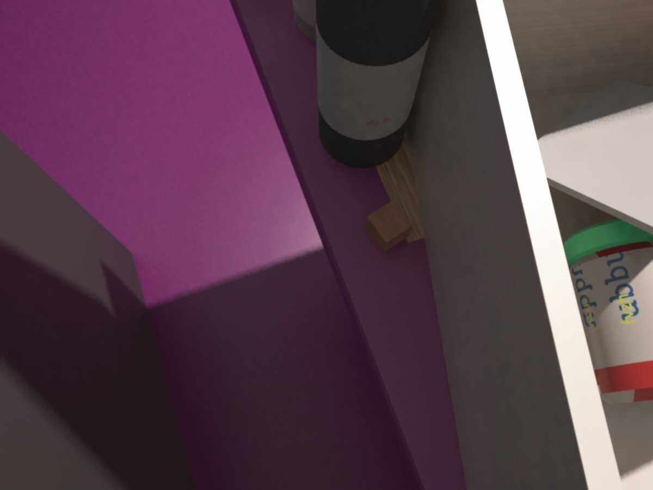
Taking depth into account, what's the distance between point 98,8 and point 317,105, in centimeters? 116.7
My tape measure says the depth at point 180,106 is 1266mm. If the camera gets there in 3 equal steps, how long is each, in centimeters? 42.2
